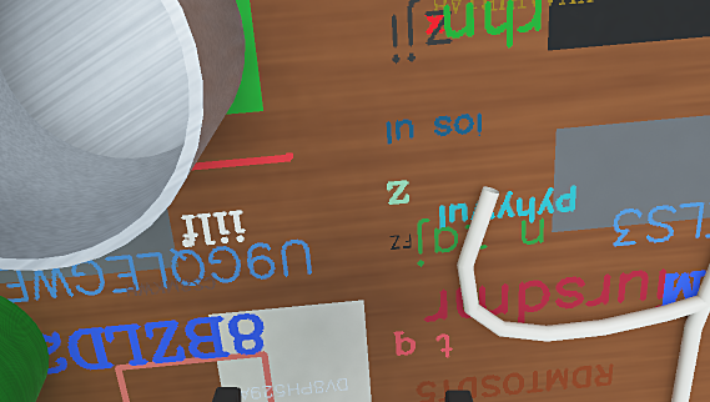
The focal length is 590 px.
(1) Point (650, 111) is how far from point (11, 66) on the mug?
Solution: 23 cm
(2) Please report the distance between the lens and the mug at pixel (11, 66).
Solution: 19.6 cm
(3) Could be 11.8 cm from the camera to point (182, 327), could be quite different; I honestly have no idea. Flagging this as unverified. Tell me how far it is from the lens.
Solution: 24.2 cm
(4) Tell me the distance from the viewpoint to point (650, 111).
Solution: 22.2 cm
